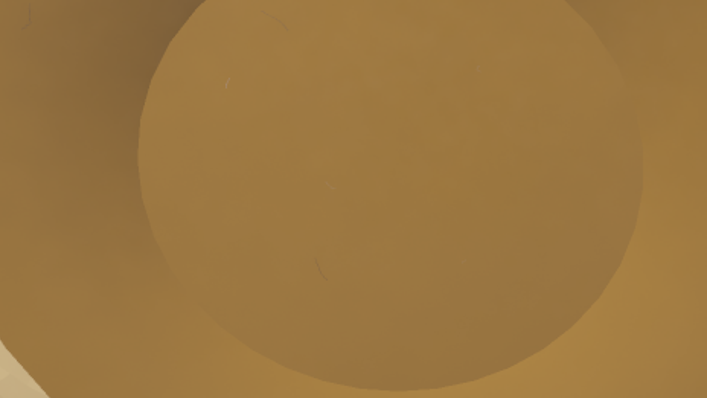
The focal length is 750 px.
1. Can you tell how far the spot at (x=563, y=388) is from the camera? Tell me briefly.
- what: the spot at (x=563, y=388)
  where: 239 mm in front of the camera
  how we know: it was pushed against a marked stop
239 mm, going by the figure you gave.
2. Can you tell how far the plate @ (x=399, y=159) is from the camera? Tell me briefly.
It's 215 mm away.
